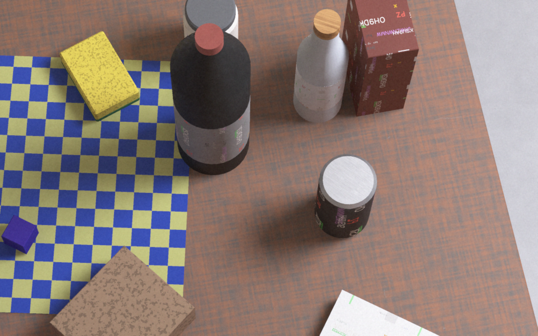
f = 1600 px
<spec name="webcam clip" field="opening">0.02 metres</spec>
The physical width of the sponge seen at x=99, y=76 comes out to 0.06 metres.
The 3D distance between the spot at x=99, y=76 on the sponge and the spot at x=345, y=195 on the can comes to 0.36 metres.
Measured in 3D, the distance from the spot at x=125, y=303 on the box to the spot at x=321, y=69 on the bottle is 0.35 metres.
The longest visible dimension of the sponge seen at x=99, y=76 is 0.1 metres.
